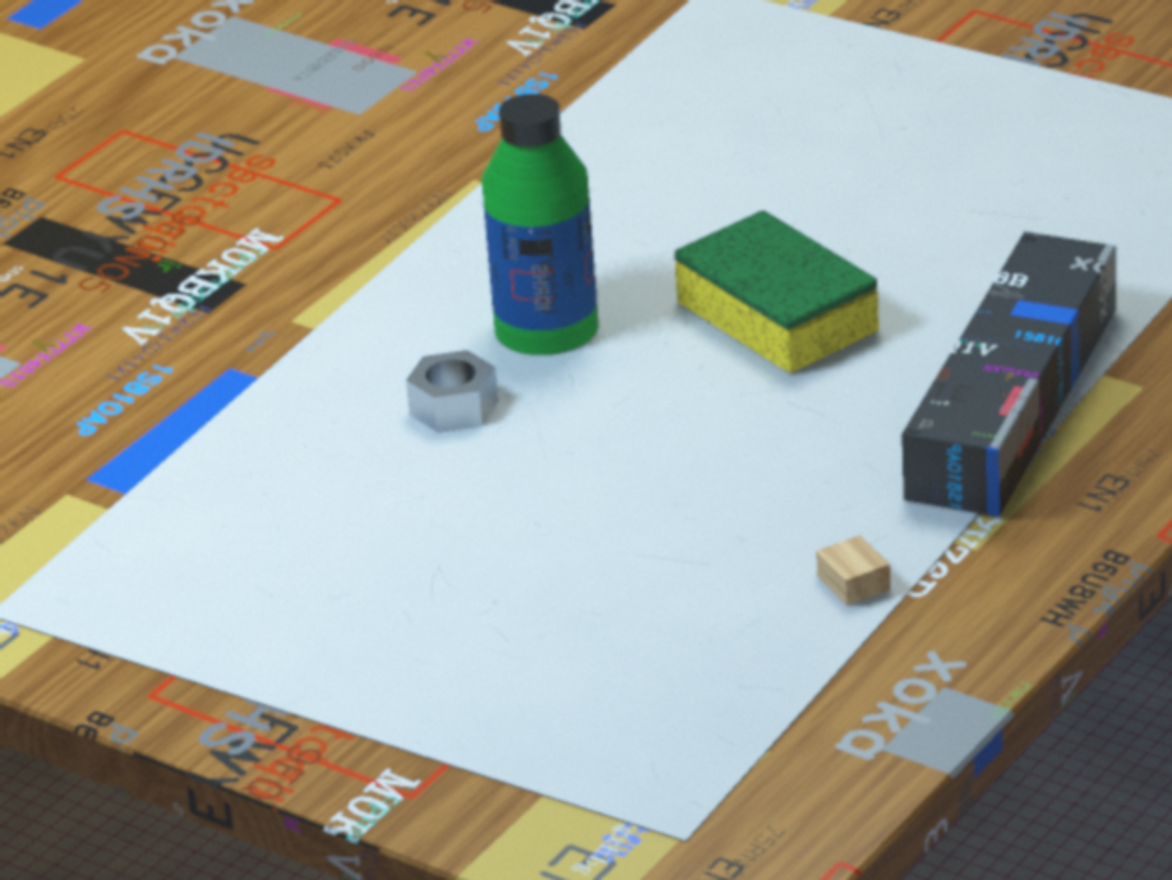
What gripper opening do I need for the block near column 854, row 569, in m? 0.03 m
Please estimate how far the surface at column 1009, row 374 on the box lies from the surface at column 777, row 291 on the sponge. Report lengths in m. 0.14 m
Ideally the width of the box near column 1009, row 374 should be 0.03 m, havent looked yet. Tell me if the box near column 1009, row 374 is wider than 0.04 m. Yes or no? Yes
